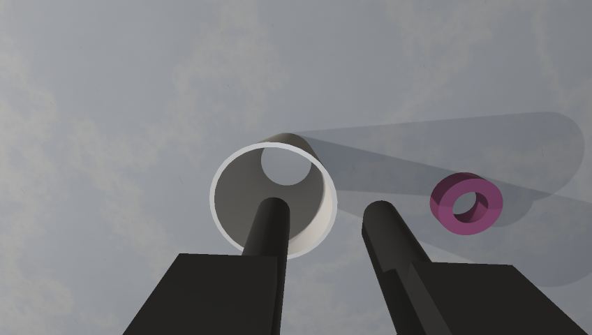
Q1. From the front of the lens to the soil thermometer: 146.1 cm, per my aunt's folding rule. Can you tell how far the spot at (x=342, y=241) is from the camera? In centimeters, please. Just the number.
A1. 29

